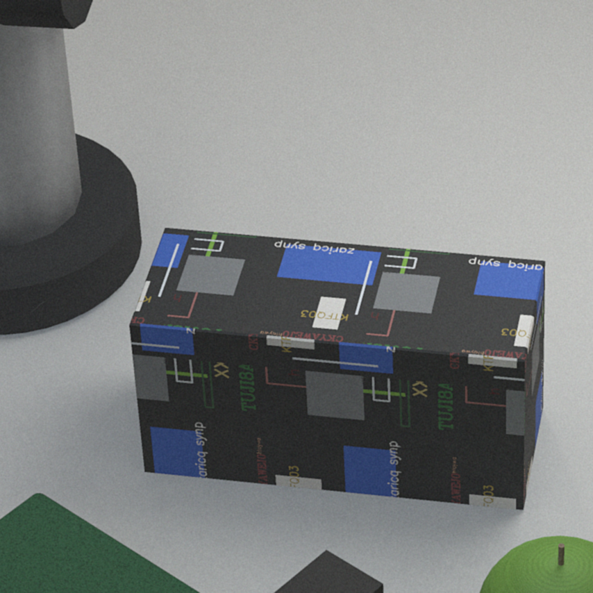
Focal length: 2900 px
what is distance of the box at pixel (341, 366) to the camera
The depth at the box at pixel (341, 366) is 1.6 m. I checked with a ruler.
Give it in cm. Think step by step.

Distance = 160.0 cm (your figure)
No estimate is needed, so the answer is 160.0 cm.
